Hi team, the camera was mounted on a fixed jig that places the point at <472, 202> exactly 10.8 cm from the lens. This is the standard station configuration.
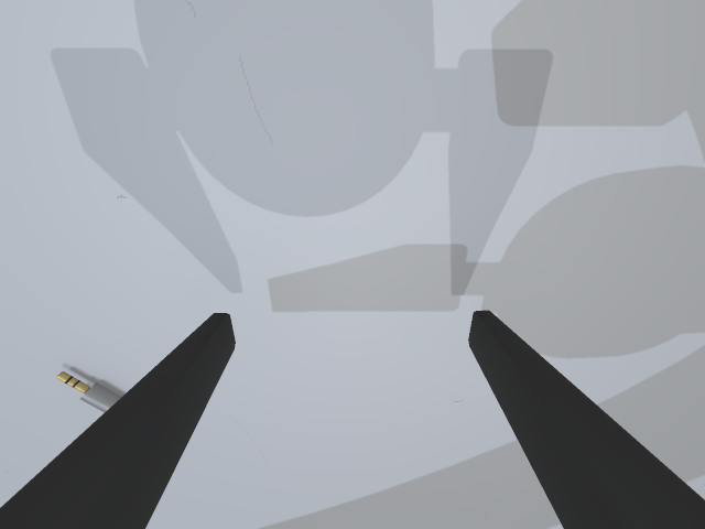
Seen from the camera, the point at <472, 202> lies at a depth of 10.8 cm.
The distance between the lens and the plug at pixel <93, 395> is 14.2 cm.
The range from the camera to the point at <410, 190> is 10.7 cm.
